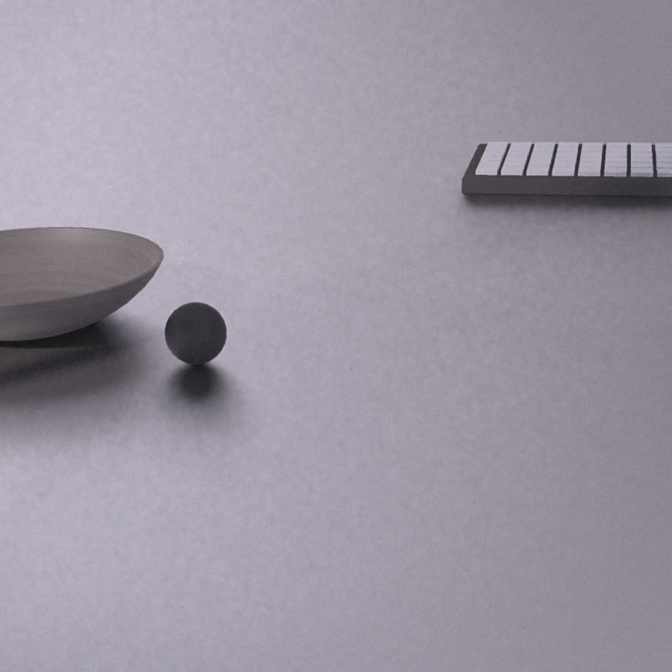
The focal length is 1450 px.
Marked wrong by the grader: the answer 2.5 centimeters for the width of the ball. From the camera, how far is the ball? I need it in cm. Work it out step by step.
Real size ≈ 3.2 cm
Edges: (173, 355), (217, 311)
Size in the image = √((217 − 173)² + (355 − 311)²) = 62 px
Depth = focal length × real size ÷ size in the image = 1450 × 3.2 ÷ 62 = 74.8 cm
